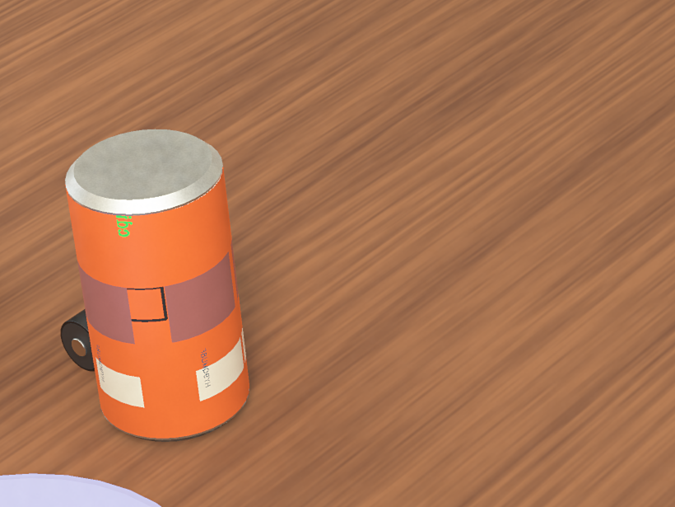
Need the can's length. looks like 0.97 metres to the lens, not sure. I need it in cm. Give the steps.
Distance from the camera: about 104.9 cm
Edge pixels: (138, 130), (177, 440)
Apparent size = sqrt((177 - 138)^2 + (440 - 130)^2) = 312 px
Focal length: about 2460 px
Real size = distance from the camera * apparent size / focal length = 104.9 * 312 / 2460 = 13.3 cm
